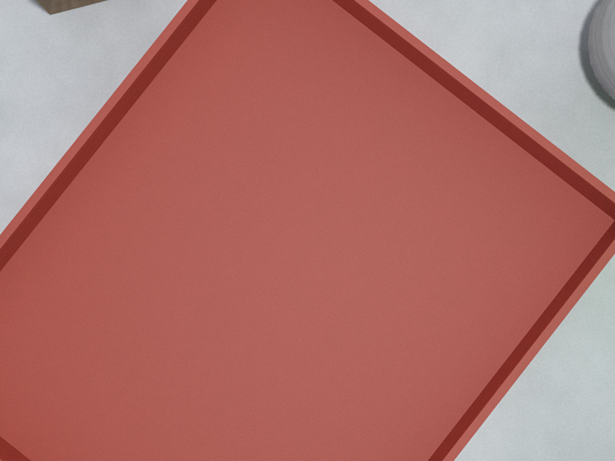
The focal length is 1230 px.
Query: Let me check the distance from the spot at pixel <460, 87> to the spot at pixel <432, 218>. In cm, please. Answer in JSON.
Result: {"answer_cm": 5}
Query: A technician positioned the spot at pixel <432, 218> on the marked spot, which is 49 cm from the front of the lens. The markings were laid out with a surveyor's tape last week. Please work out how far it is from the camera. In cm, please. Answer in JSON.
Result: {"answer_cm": 49}
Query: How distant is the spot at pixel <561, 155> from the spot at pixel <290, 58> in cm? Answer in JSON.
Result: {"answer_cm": 11}
